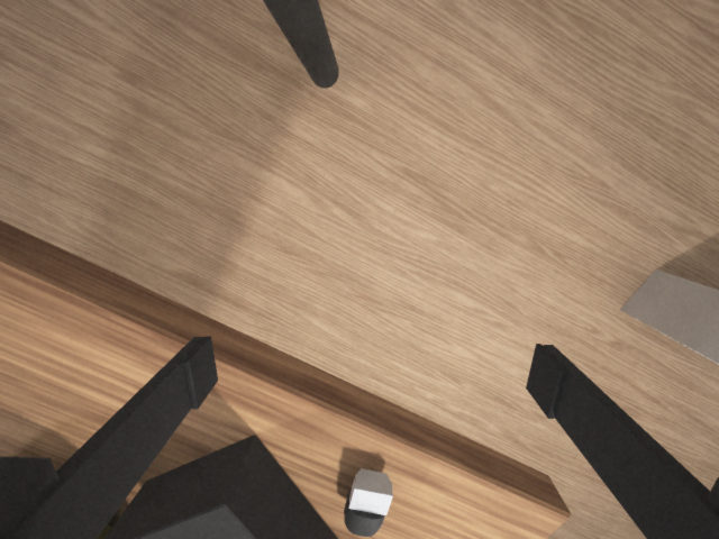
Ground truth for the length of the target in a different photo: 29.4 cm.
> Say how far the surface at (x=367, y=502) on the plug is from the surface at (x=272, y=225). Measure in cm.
100.3 cm
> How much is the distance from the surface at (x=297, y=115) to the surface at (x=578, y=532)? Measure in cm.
227.1 cm
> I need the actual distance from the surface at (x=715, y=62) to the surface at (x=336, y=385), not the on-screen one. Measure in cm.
143.9 cm
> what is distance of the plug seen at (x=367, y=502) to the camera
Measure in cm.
17.2 cm
